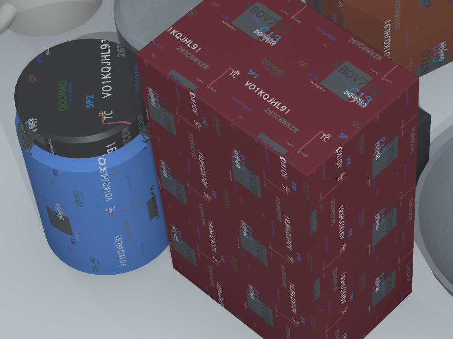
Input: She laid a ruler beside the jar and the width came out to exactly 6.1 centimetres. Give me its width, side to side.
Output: 6.1 centimetres wide.
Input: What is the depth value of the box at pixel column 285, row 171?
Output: The camera is 66.6 centimetres from the box at pixel column 285, row 171.
